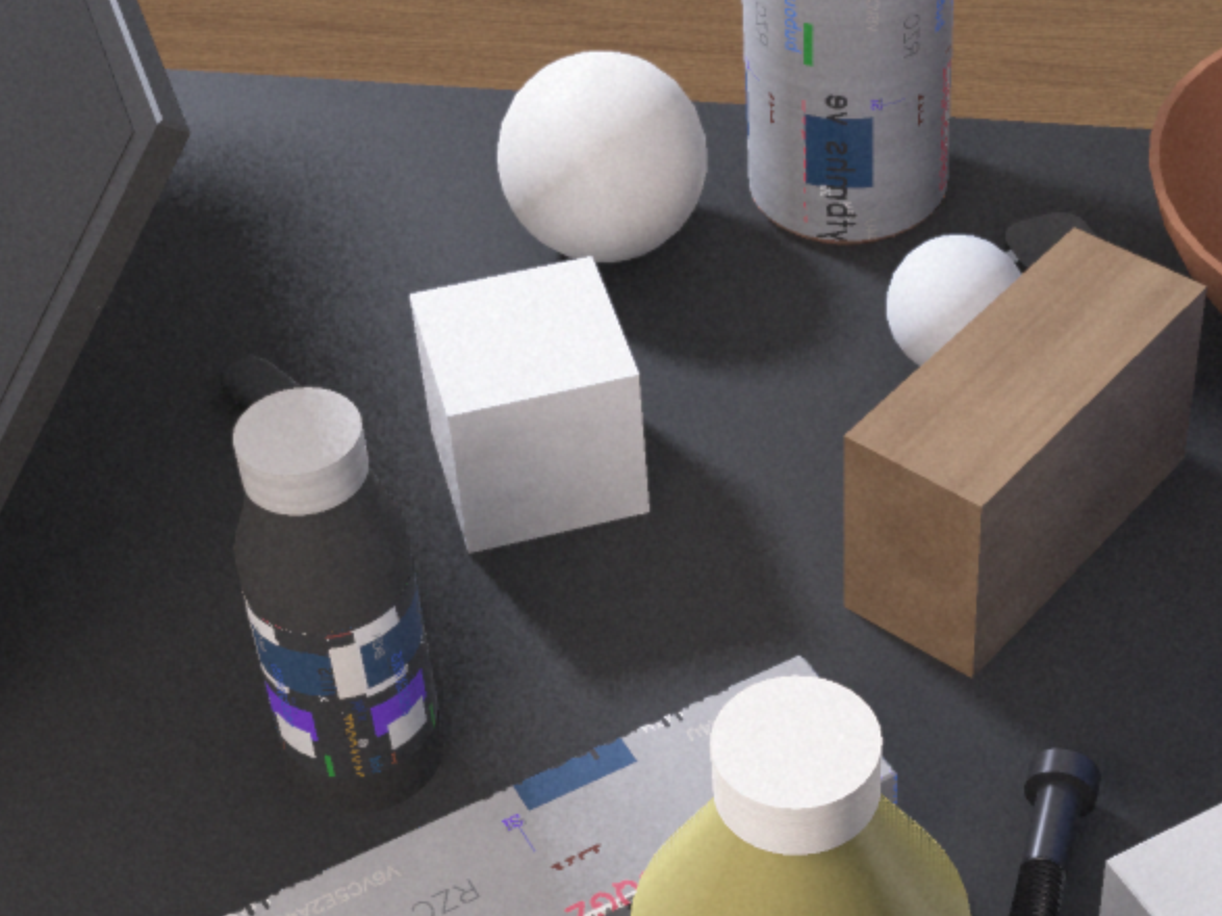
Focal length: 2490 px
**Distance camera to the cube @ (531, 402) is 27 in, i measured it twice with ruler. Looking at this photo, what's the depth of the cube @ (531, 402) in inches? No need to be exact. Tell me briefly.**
The stated value is 27 in.

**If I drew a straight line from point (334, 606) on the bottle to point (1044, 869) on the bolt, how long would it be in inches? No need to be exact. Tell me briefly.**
Straight line: 7 in.

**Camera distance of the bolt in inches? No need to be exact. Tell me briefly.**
That's 24 in.

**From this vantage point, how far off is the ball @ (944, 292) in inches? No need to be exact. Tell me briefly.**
29 in from the camera.

